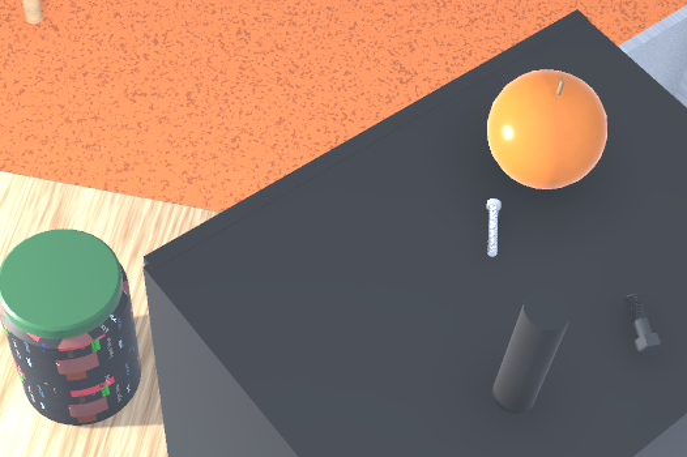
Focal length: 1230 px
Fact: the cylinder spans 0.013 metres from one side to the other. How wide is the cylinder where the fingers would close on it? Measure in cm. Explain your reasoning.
Physical size = 1.3 cm (as stated)
So the width is 1.3 cm.
